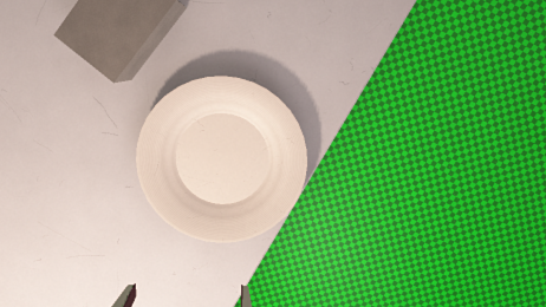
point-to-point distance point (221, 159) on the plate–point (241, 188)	1.3 inches
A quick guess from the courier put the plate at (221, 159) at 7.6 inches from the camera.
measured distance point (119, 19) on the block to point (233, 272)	10.2 inches
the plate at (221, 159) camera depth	16.2 inches
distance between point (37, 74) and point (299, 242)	34.3 inches
